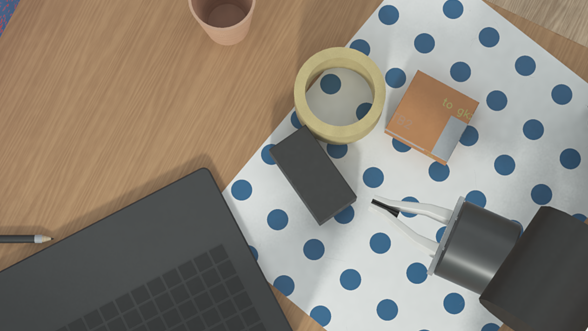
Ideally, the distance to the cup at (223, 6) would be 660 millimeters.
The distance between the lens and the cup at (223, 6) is 1505 millimeters.
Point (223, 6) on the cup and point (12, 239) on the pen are 348 millimeters apart.
